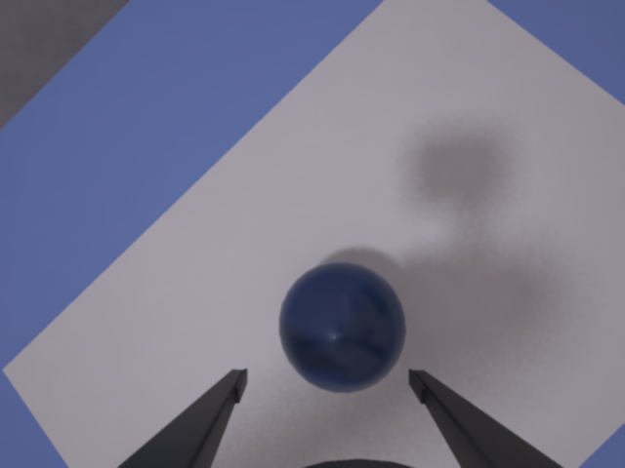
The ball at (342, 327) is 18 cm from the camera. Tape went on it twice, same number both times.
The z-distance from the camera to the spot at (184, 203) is 29 cm.
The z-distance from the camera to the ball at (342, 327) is 18 cm.
